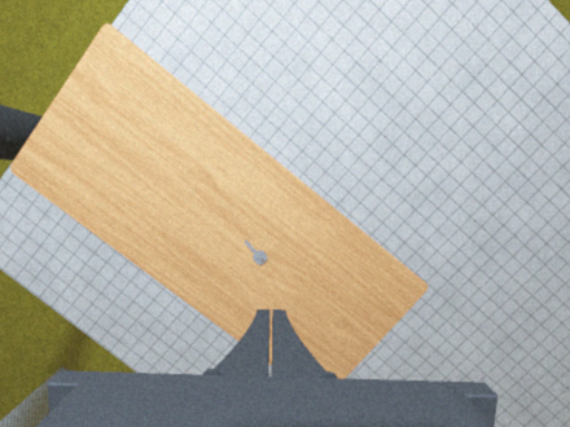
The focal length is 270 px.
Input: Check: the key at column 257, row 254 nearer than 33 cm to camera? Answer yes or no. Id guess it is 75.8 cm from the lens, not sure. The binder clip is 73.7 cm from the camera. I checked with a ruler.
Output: No.
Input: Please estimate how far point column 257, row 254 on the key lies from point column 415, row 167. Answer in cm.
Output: Looks like 26.7 cm.
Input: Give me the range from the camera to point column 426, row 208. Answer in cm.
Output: The camera is 41.8 cm from point column 426, row 208.
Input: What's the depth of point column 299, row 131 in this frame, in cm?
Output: I'd say 39.4 cm.
